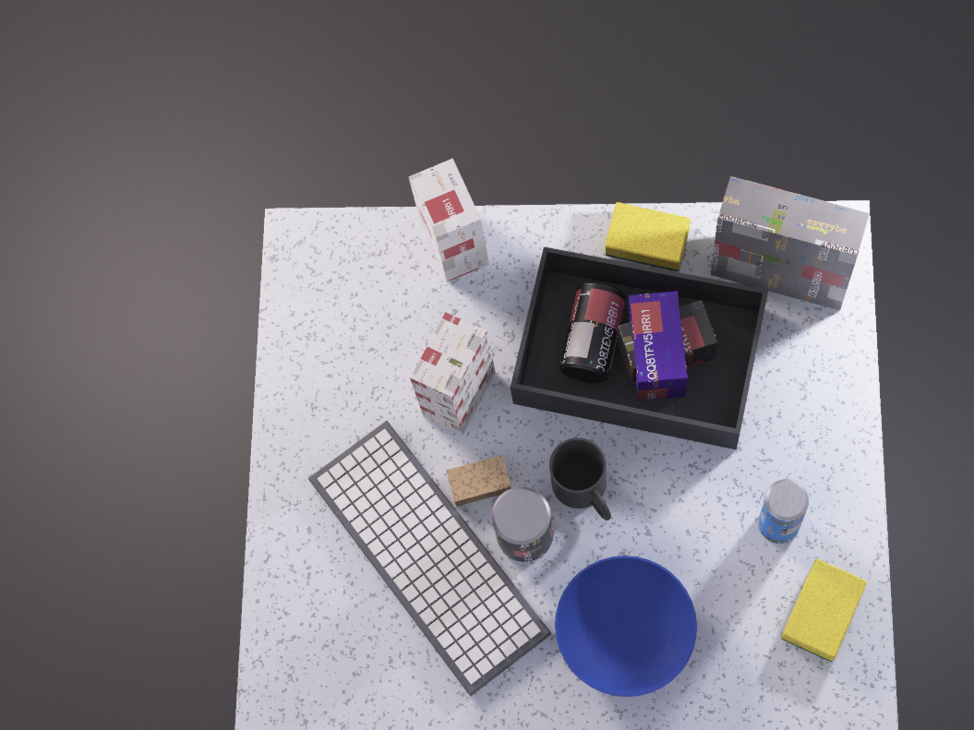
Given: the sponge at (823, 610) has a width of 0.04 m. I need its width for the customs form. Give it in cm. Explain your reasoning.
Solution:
True size ≈ 4.0 cm (as stated)
Answer: 4.0 cm
